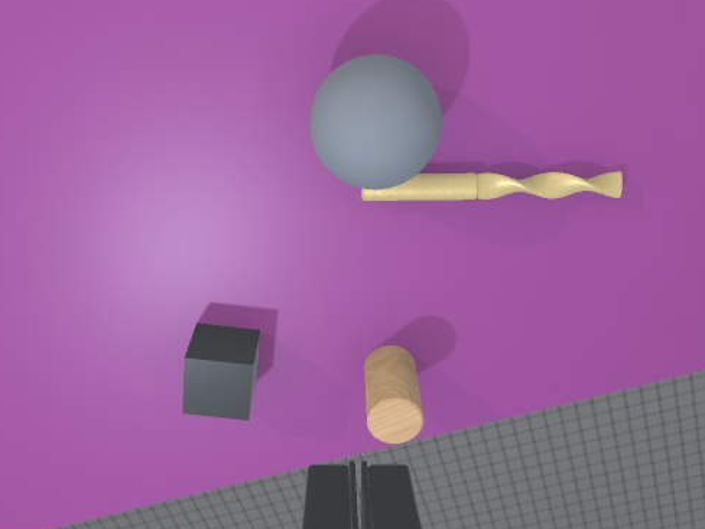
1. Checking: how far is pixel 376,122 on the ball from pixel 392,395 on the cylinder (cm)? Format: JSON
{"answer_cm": 13.8}
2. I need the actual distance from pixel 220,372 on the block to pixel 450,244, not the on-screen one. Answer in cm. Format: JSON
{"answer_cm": 13.3}
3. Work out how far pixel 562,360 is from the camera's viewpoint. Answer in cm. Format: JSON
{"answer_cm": 40.6}
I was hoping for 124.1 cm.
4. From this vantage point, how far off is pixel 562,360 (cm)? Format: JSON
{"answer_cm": 40.6}
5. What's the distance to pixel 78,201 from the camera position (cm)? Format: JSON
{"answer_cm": 36.2}
